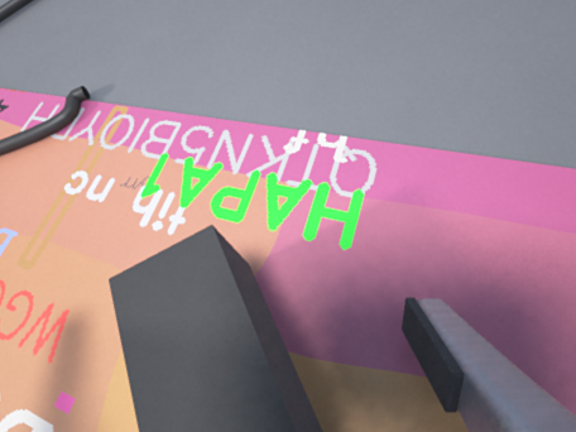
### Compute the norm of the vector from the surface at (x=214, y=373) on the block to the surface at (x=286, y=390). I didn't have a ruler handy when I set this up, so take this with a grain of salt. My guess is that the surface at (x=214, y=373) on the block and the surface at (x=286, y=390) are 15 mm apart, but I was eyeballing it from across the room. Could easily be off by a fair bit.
approx 12 mm

